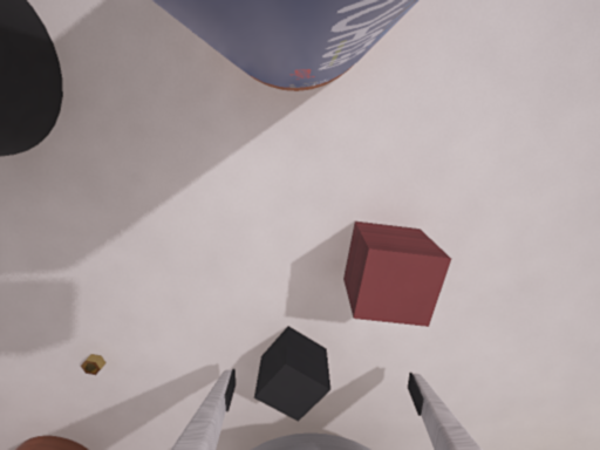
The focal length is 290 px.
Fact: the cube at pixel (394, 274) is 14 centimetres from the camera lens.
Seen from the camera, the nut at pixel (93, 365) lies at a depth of 21 centimetres.
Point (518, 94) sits 15 centimetres from the camera.
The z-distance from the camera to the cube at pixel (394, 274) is 14 centimetres.
